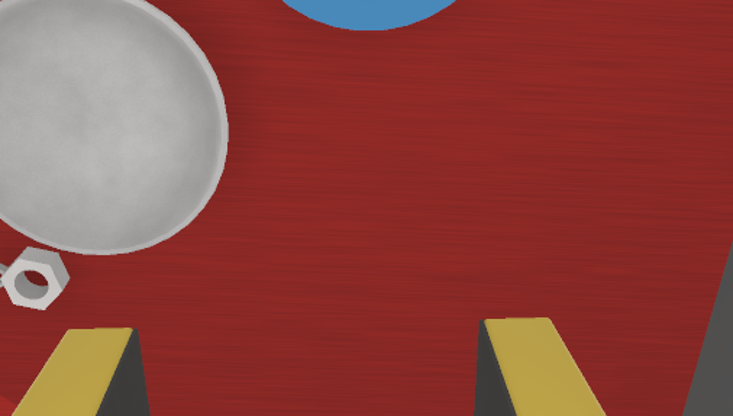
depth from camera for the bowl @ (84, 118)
approximately 0.44 meters
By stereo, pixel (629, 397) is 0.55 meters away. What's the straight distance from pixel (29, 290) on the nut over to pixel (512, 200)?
approximately 0.305 meters
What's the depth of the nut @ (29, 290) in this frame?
approximately 0.478 meters
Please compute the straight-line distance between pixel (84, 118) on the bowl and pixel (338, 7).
approximately 0.159 meters
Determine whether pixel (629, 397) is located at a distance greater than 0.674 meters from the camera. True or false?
false
